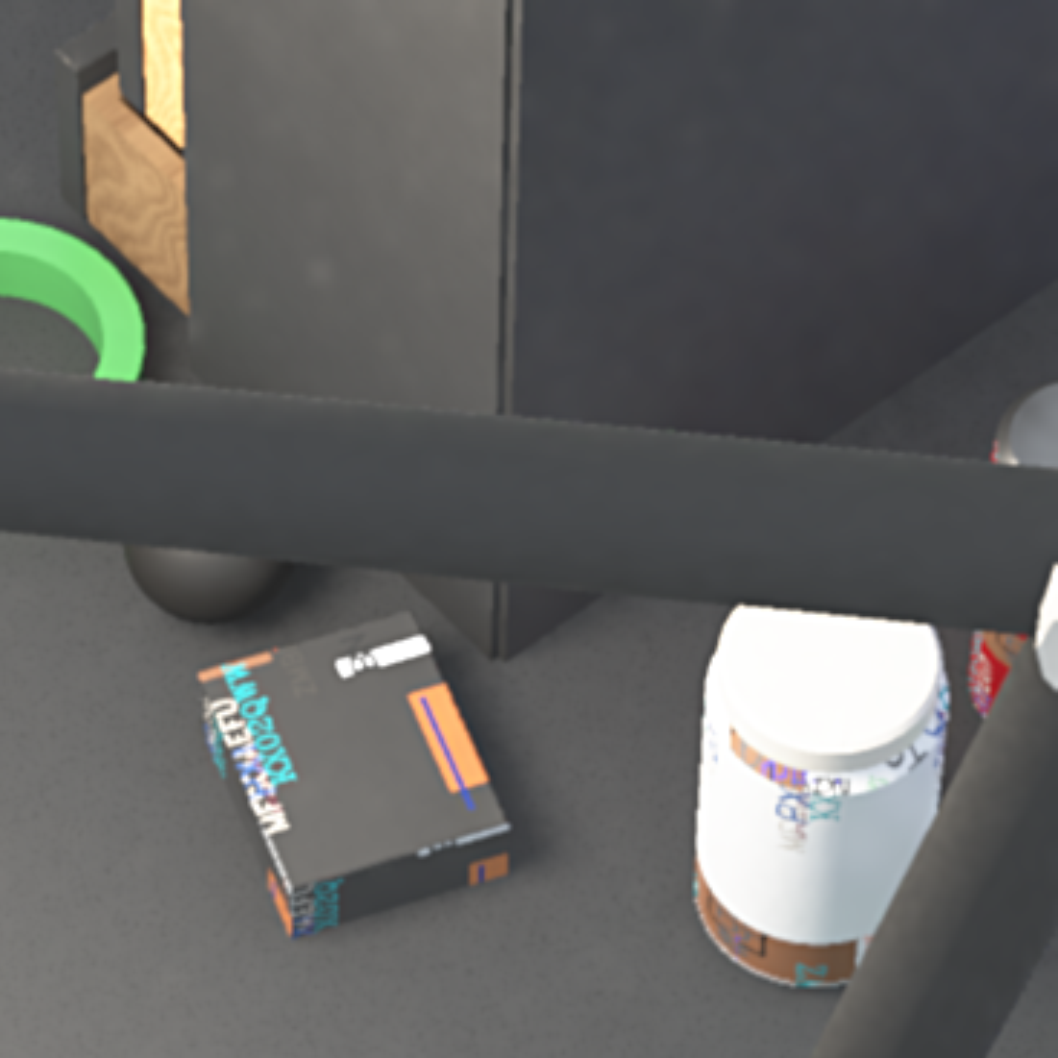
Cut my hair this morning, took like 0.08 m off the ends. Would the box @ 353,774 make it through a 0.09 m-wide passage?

Yes.

